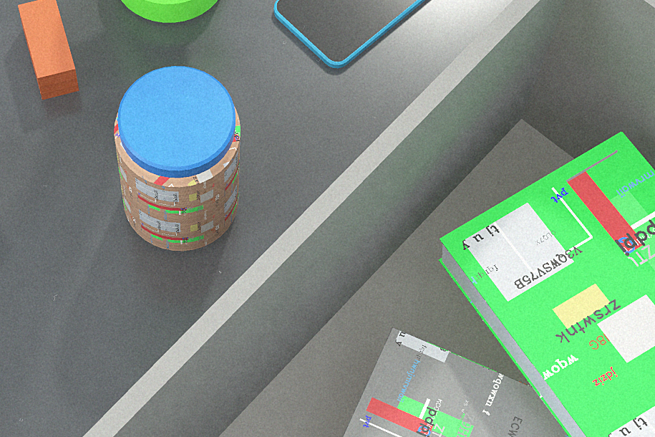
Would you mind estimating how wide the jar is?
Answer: 8.3cm
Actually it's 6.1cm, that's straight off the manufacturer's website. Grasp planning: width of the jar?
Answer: 6.1cm
